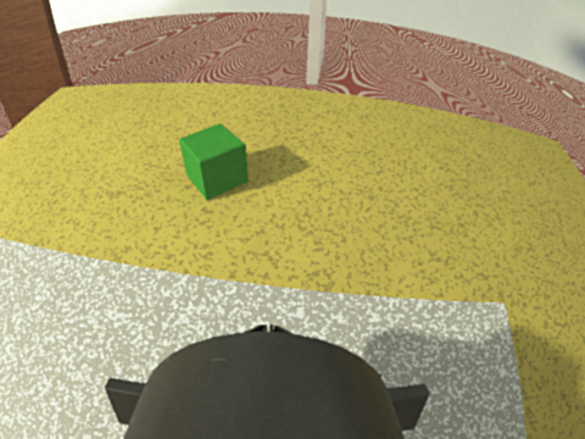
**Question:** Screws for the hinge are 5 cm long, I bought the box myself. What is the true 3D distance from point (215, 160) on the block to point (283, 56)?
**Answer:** 268 cm.

